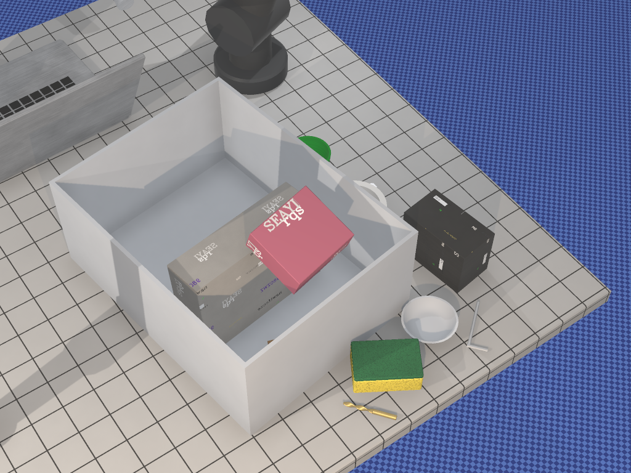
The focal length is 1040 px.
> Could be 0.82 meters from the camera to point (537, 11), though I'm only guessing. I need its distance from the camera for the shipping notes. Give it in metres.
2.97 meters
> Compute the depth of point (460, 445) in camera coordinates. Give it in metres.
2.13 meters
